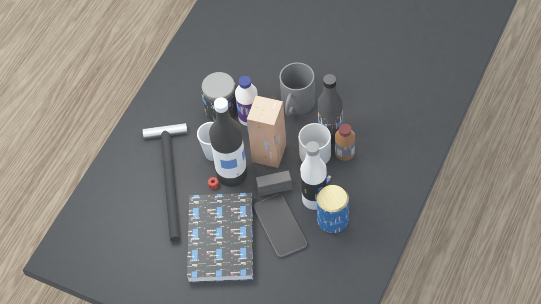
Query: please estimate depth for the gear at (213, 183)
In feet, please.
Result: Approximately 8.8 ft.
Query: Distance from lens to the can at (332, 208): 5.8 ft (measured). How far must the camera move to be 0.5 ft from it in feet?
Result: That comes to 5.3 ft.
